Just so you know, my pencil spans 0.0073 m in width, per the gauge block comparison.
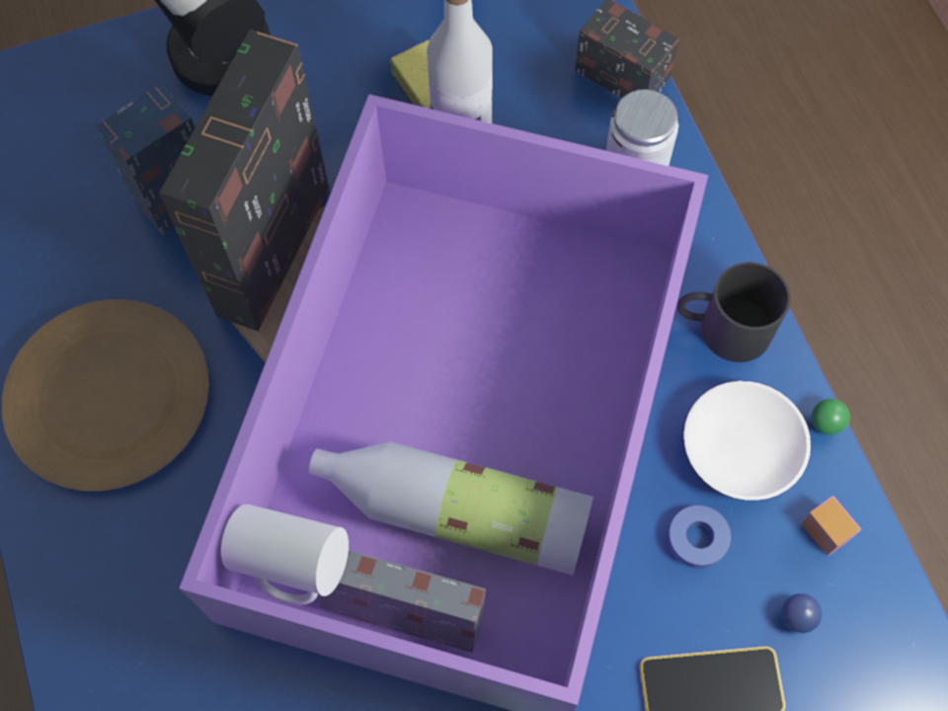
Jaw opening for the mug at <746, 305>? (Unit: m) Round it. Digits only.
0.1
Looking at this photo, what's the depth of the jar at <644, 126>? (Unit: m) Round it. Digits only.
1.5
